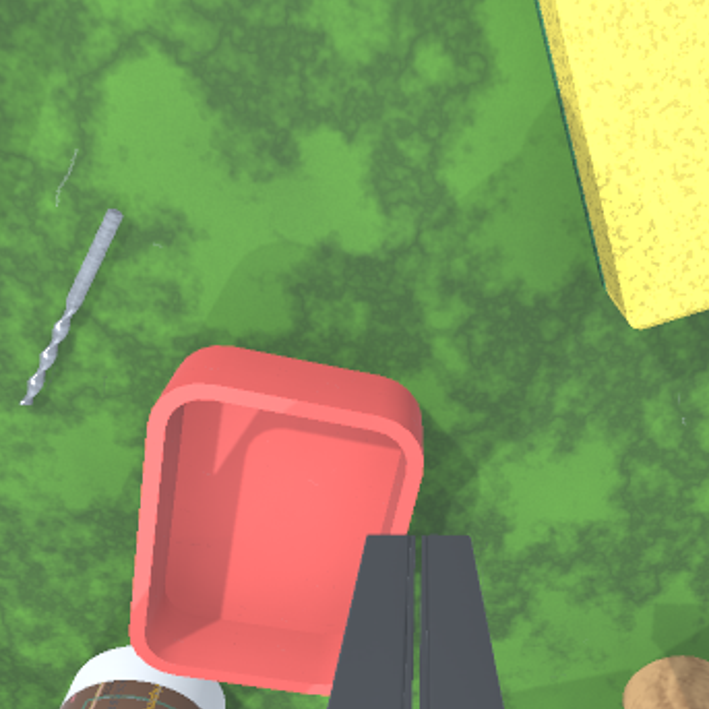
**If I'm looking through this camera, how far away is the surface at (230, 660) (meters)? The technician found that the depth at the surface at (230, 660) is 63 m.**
That 63 m doesn't fit this picture. I'd estimate 0.24 m.

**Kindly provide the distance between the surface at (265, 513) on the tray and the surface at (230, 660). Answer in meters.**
about 0.047 m

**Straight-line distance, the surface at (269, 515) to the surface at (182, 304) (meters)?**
about 0.069 m

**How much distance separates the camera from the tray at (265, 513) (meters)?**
about 0.238 m

